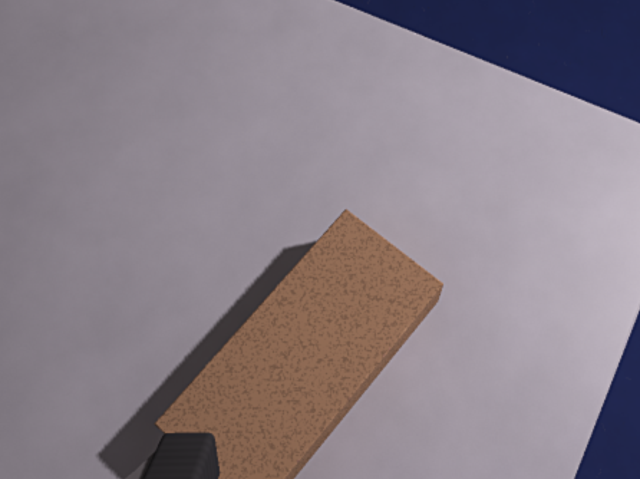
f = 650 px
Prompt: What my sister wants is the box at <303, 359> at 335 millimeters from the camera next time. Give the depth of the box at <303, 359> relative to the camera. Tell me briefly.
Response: Looks like 357 millimeters.

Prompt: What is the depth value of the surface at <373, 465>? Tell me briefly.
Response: I'd estimate 377 millimeters.

